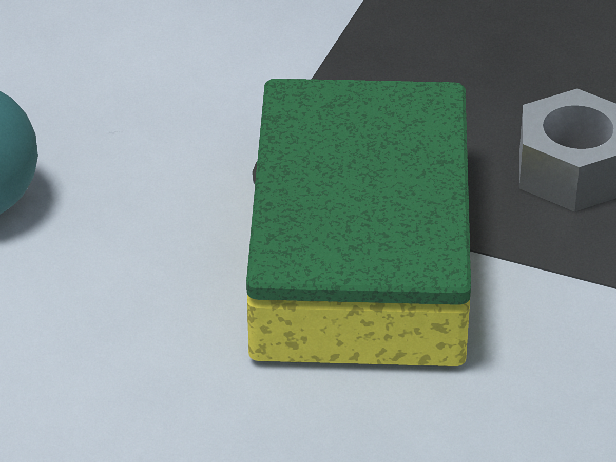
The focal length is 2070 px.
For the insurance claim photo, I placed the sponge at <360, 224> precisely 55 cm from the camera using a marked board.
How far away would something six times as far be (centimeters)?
330
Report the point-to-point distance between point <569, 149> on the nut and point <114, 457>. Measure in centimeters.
16.3
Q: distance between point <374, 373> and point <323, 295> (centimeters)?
3
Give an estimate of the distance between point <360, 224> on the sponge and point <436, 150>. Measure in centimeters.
3.8
